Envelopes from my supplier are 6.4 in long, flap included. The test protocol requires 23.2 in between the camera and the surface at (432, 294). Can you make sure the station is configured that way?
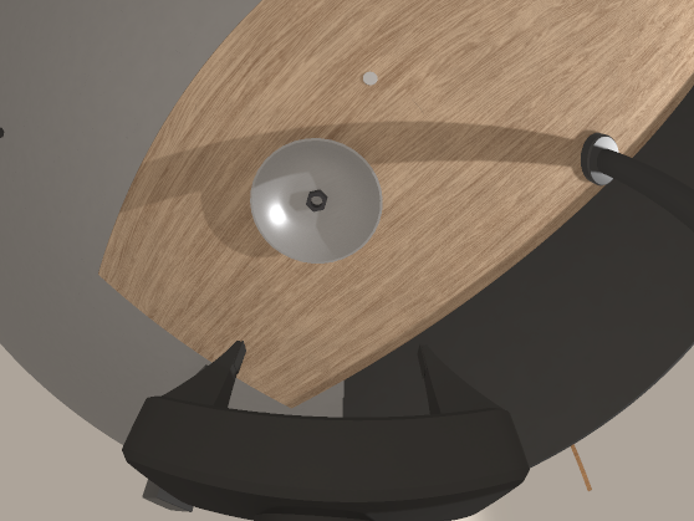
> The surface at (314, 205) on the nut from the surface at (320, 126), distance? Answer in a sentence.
The 3D distance between the surface at (314, 205) on the nut and the surface at (320, 126) comes to 4.3 in.
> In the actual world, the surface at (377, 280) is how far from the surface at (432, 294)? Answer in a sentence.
The segment joining the surface at (377, 280) and the surface at (432, 294) has a length of 3.9 in.
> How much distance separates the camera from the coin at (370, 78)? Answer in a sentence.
Measured from the camera, the coin at (370, 78) is 12.3 in away.
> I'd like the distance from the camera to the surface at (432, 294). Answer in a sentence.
The surface at (432, 294) has a depth from the camera of 18.7 in.
